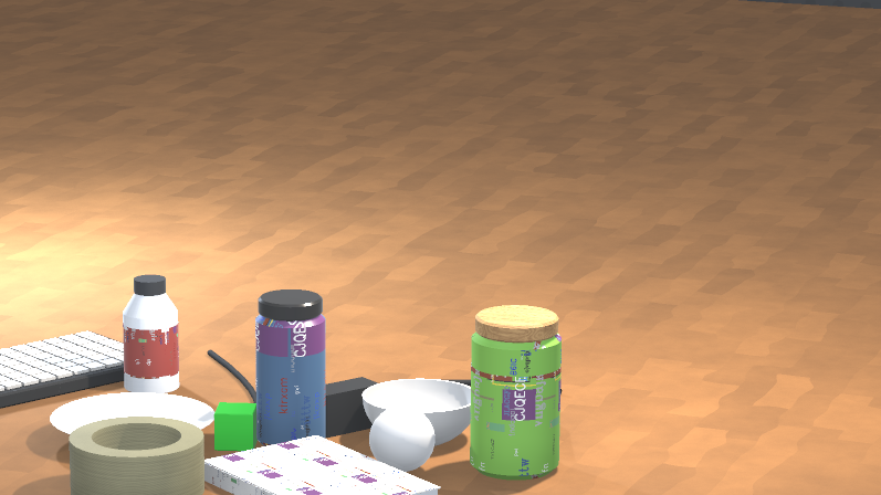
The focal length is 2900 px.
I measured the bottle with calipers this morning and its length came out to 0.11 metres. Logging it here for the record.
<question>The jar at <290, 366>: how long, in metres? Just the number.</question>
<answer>0.13</answer>
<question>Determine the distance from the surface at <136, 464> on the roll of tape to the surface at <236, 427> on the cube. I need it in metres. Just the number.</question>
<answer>0.18</answer>
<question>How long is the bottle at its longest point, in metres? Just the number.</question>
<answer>0.11</answer>
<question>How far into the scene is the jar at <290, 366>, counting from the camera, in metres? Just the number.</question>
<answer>2.54</answer>
